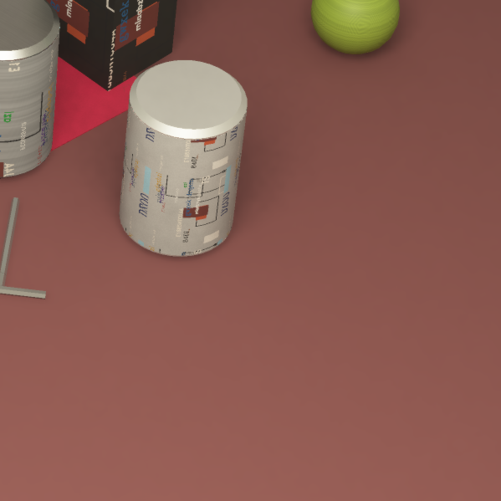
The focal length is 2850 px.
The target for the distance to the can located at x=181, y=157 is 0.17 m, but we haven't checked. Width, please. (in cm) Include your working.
Distance ≈ 179.8 cm
Endpoints: (125, 151), (239, 165)
Apparent size = √((239 - 125)² + (165 - 151)²) = 115 px
Physical size = distance × apparent size / focal length = 179.8 × 115 / 2850 = 7.3 cm
